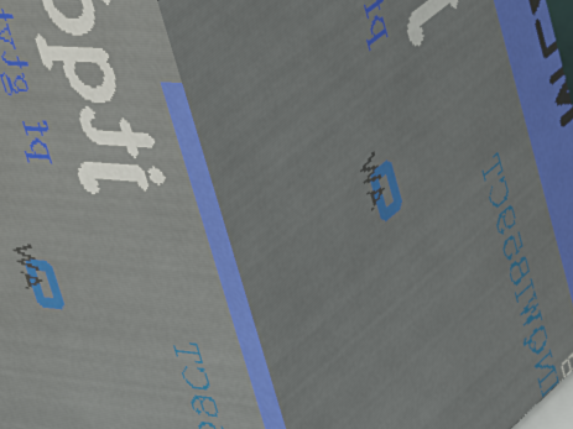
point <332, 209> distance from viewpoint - 525 mm
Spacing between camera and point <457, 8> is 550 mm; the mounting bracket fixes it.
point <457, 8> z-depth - 550 mm
